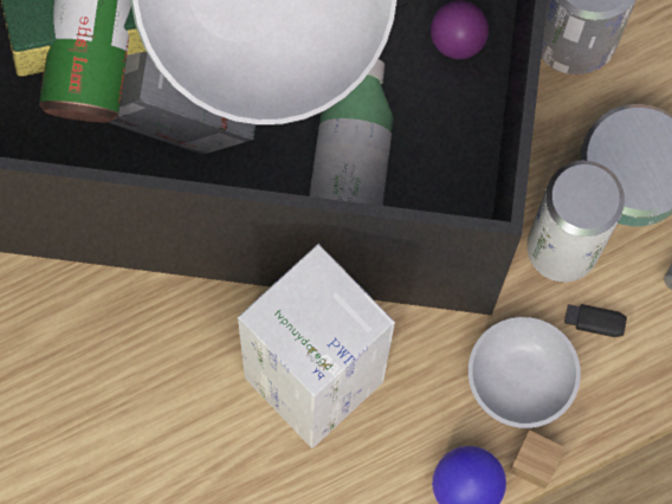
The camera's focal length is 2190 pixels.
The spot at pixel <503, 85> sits 162 centimetres from the camera.
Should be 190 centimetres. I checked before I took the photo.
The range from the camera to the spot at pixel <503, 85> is 190 centimetres.
